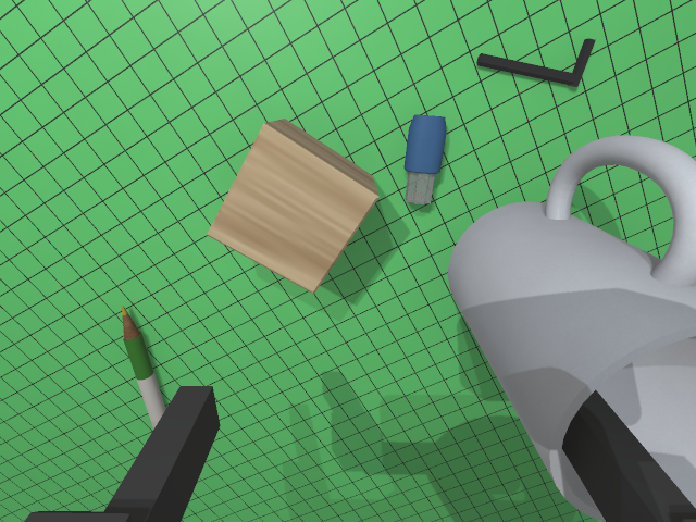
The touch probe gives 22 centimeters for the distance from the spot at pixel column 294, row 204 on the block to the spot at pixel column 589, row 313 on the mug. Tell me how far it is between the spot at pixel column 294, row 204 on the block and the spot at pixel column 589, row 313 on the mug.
22 centimeters
